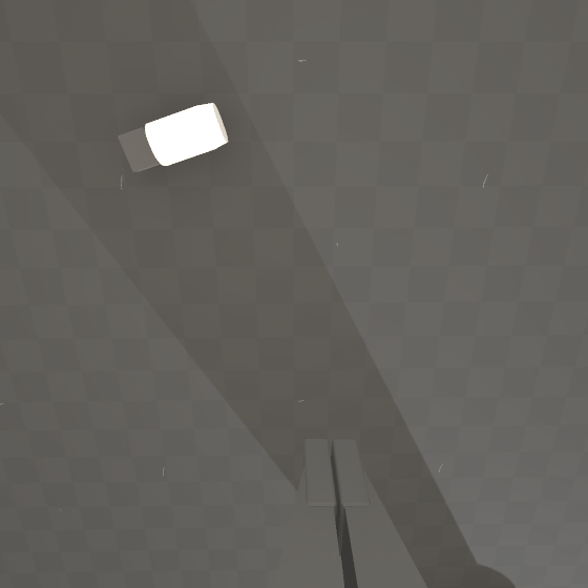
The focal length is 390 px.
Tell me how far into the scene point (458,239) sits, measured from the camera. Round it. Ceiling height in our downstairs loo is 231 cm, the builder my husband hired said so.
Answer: Close to 17 cm.
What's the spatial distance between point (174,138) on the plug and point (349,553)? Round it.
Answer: Somewhere around 14 cm.
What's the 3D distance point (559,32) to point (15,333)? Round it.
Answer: Looks like 27 cm.
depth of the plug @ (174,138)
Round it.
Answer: Its depth is about 14 cm.
